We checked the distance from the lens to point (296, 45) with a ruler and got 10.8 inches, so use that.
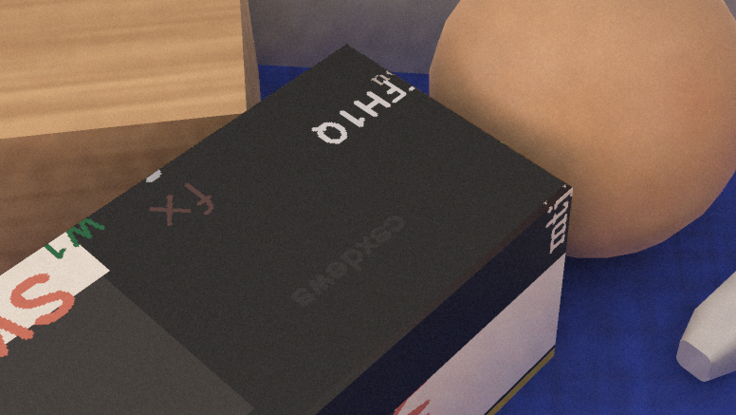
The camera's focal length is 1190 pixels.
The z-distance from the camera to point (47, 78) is 8.4 inches.
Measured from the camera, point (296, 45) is 10.8 inches away.
